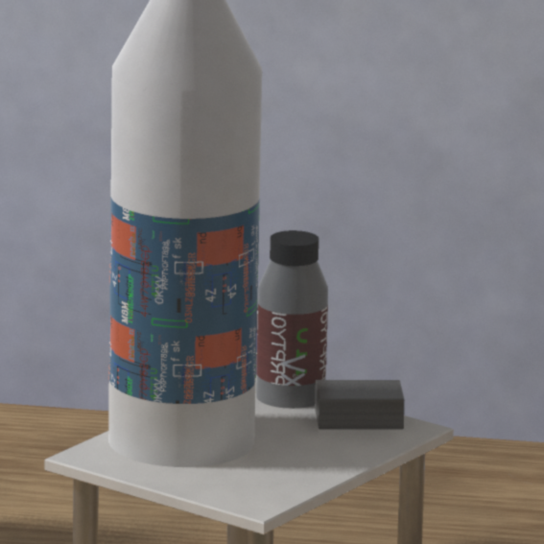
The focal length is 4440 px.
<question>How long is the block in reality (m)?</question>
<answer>0.05</answer>
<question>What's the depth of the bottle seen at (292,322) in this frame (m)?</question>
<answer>2.71</answer>
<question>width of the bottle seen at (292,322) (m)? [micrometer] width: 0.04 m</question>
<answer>0.04</answer>
